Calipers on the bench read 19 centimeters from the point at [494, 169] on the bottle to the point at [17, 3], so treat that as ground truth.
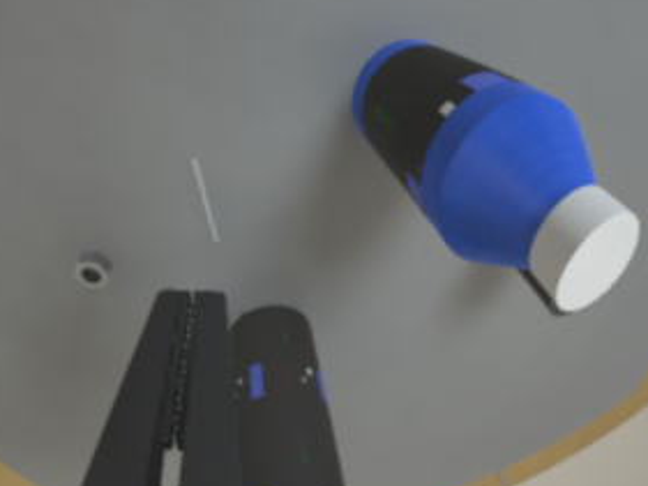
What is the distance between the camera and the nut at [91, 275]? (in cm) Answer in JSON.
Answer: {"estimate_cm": 20.1}
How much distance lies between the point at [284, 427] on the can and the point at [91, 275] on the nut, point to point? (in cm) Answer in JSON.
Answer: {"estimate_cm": 13.2}
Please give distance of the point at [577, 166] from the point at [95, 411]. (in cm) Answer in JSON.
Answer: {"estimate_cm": 35.8}
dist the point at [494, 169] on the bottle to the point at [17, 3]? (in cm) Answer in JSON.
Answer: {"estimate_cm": 19}
